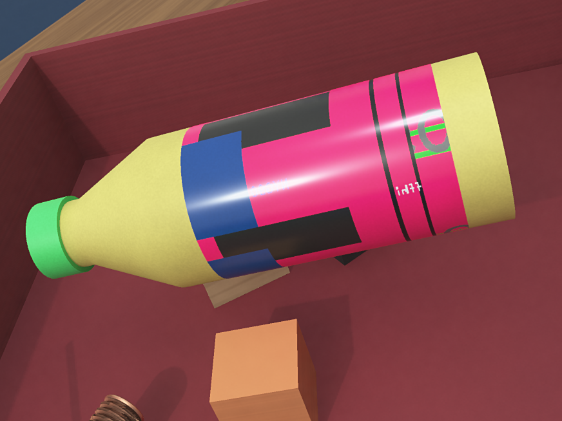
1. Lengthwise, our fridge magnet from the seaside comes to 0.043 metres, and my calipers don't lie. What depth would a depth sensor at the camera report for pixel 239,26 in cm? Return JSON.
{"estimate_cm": 38.9}
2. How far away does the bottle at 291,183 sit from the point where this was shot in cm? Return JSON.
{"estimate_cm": 23.6}
